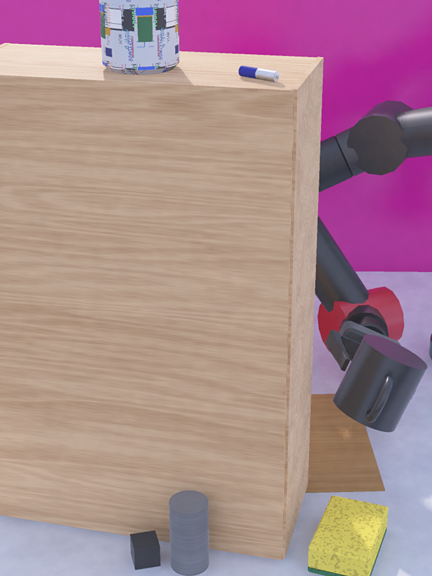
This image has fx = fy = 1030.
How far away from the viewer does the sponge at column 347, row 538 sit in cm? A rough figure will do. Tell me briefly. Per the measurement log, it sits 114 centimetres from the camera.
Based on your figure, 114 centimetres.
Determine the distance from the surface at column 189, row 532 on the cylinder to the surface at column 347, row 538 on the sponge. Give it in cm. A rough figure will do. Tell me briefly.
Straight line: 18 centimetres.
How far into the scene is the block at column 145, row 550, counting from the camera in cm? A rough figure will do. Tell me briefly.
It's 114 centimetres away.
